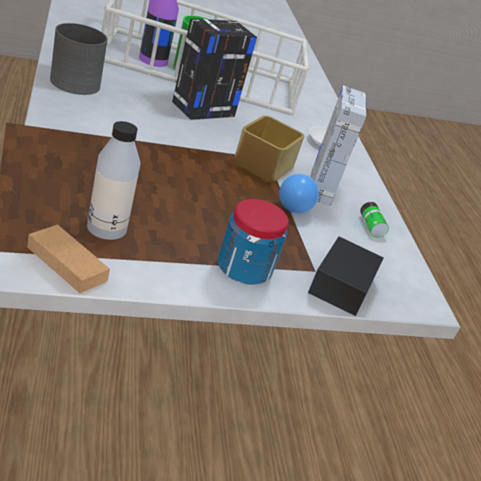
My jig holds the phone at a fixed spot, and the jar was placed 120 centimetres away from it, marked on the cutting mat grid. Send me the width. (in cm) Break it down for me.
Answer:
Depth = 120.0 cm (given)
Opposite edges: (225, 232), (280, 251)
Span in the image = sqrt((280 - 225)**2 + (251 - 232)**2) = 58 px
Focal length ~ 670 px
Real span = depth * span in the image / focal length = 120.0 * 58 / 670 = 10.4 cm
